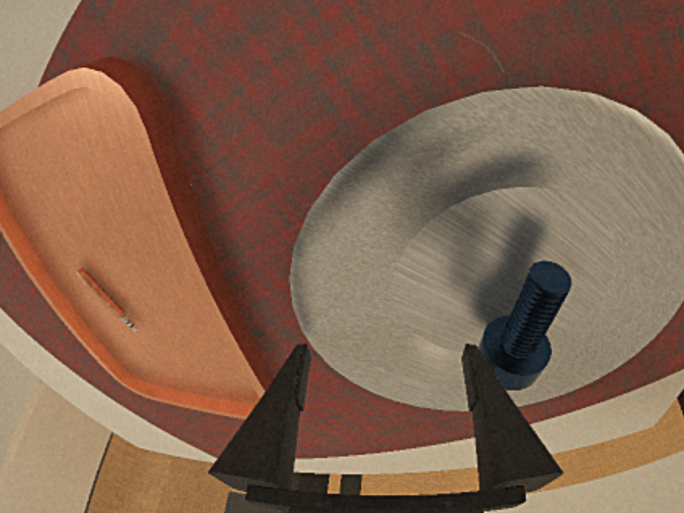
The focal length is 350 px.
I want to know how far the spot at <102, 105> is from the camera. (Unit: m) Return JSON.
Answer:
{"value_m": 0.098}
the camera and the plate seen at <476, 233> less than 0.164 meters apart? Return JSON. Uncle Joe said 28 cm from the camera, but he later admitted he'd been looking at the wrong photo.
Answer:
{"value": true}
